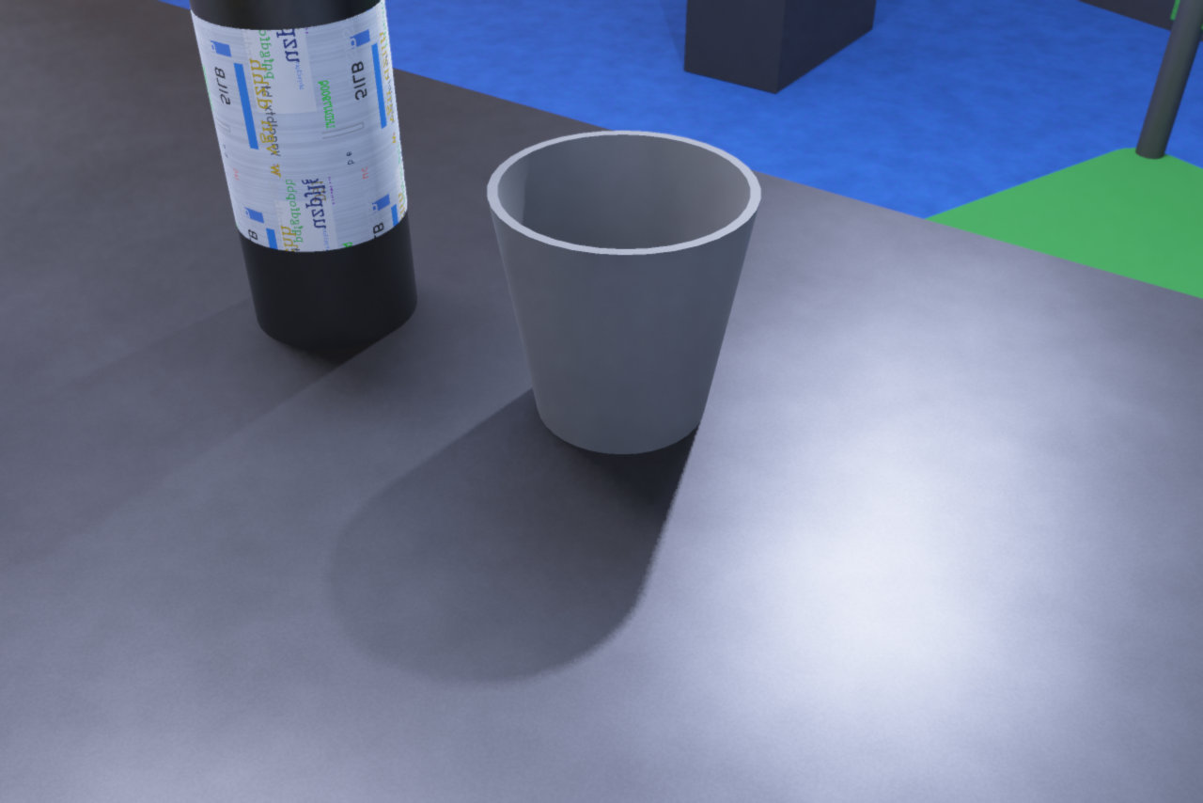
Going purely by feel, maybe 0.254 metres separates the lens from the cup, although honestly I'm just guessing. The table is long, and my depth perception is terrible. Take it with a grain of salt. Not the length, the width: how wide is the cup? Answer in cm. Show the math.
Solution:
Distance ≈ 33.8 cm
Edges: (515, 315), (744, 261)
Size in pixels = √((744 - 515)² + (315 - 261)²) = 235 px
Focal length ≈ 1150 px
Actual size = distance × size in pixels / focal length = 33.8 × 235 / 1150 = 6.9 cm
